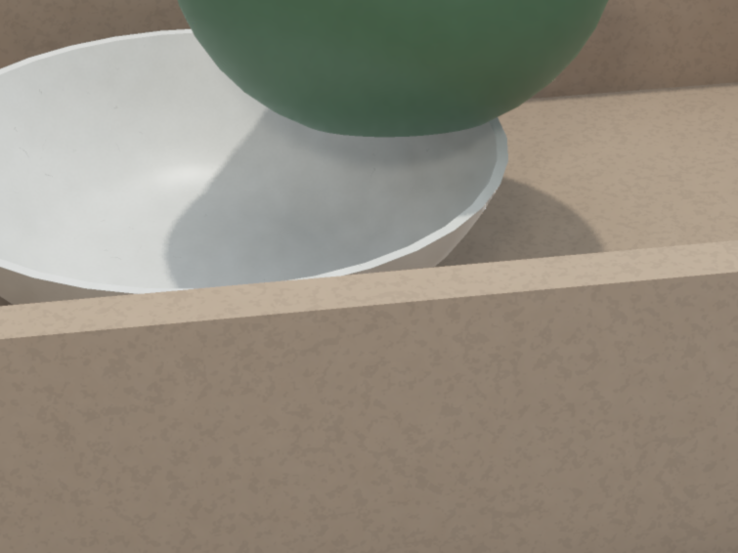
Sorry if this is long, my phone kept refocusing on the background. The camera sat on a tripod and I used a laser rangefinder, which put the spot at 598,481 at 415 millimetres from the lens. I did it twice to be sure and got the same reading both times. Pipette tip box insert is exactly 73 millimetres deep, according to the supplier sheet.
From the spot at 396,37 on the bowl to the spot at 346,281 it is 82 millimetres.
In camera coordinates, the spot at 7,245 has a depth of 515 millimetres.
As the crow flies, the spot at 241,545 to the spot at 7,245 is 137 millimetres.
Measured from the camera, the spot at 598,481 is 415 millimetres away.
